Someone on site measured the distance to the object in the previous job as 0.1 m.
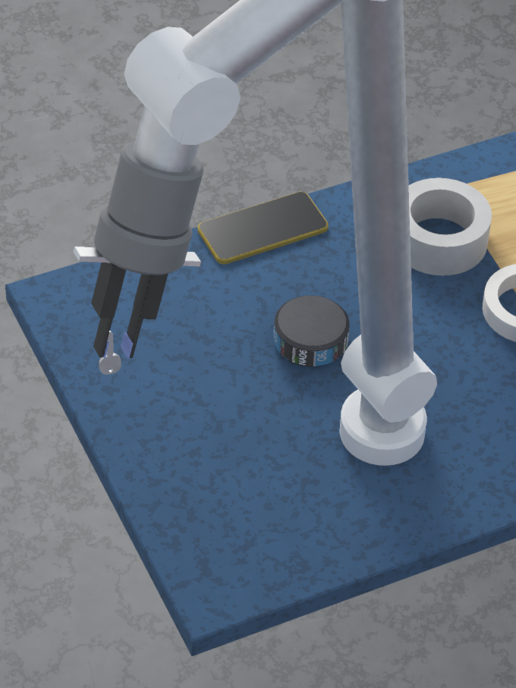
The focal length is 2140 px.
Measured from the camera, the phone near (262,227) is 2.54 m away.
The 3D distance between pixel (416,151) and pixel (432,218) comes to 1.23 m.
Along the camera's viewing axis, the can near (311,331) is 2.4 m out.
